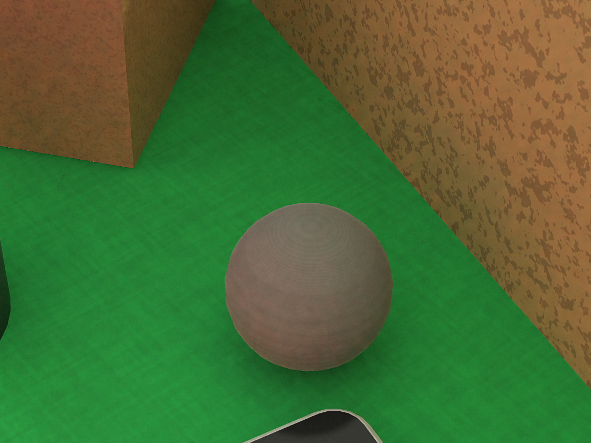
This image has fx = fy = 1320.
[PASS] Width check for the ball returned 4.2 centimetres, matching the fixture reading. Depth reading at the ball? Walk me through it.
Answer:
Real size = 4.2 cm (your figure)
Edges: (225, 286), (392, 286)
Apparent size = 392 - 225 = 167 px
Distance = focal length * real size / apparent size = 1320 * 4.2 / 167 = 33.2 cm
